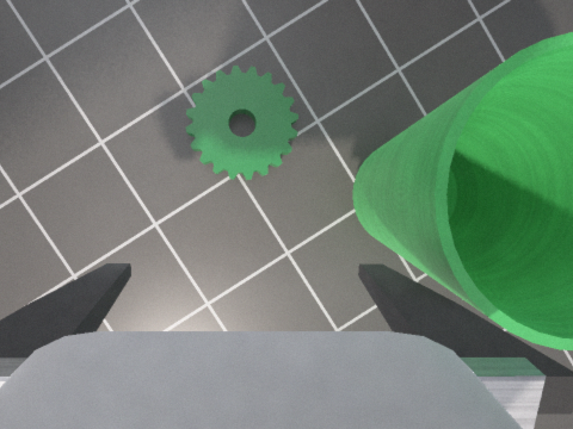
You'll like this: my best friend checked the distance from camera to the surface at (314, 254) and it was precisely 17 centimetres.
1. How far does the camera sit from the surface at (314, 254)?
Based on your figure, 17 centimetres.
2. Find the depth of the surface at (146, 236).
16 centimetres.
